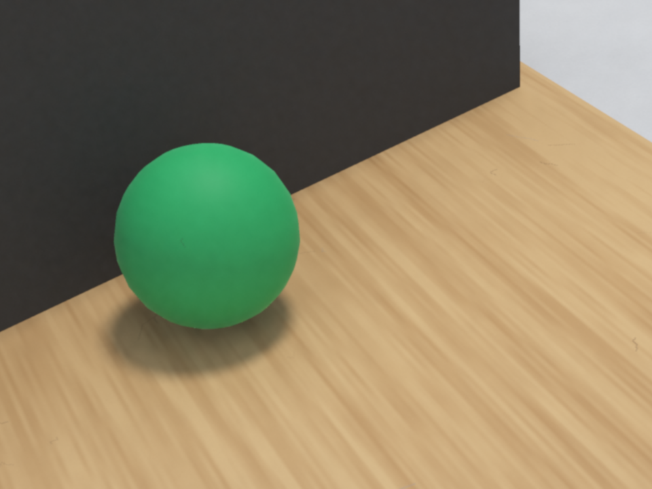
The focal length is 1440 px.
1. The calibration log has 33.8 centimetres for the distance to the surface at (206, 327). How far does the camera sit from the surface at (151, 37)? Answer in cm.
The depth is 35.6 centimeters.
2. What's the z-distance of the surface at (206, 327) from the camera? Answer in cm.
From what you told me, 33.8 centimeters.
